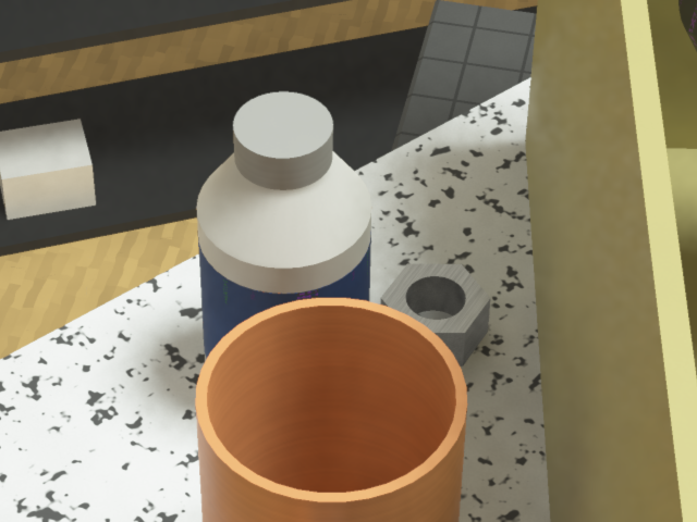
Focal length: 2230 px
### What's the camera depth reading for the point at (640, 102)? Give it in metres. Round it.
~0.51 m

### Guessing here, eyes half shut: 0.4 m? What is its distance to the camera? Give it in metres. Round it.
~0.51 m

